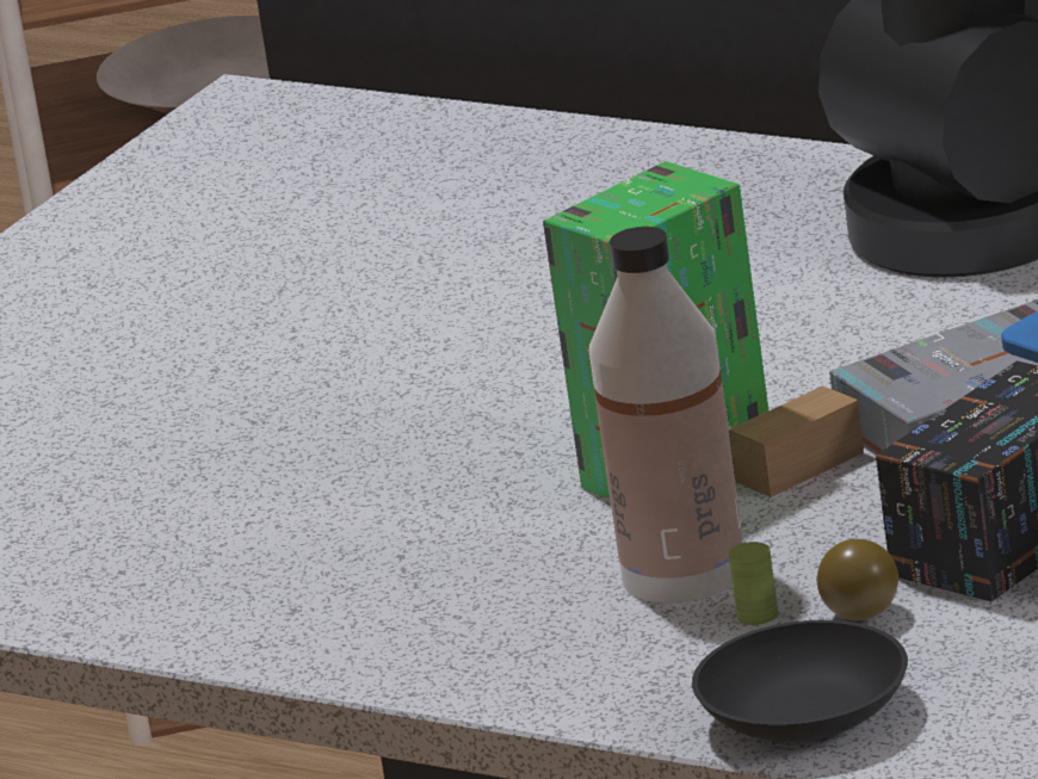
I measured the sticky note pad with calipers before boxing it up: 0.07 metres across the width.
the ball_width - 0.04 metres
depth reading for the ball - 3.29 metres
